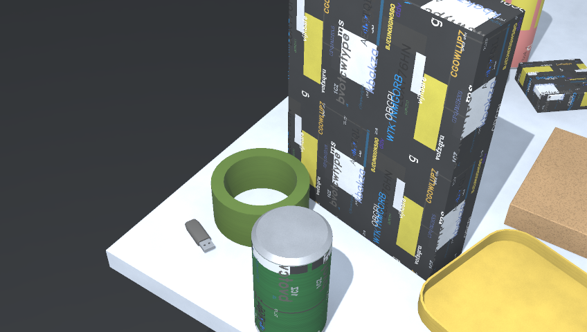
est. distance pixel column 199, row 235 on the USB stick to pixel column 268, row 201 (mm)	91
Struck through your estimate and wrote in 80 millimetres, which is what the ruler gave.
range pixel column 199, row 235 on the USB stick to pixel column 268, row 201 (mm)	80
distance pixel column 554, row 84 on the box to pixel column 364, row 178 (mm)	319
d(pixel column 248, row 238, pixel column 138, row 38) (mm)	1514
